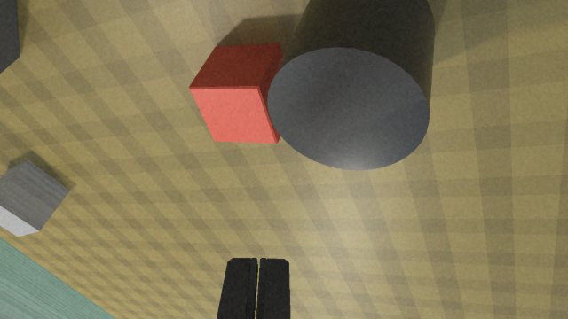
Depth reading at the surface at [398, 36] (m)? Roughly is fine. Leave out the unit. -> 0.11
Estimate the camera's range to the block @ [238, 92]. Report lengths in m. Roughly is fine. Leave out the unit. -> 0.15
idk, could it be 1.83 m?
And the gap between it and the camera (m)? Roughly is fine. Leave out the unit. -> 0.15
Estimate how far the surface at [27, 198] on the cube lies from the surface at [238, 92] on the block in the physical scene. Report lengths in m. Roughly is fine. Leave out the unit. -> 0.21
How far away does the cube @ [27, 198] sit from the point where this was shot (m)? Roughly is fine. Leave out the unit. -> 0.28
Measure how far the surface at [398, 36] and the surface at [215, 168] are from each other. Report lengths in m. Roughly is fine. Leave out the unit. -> 0.15
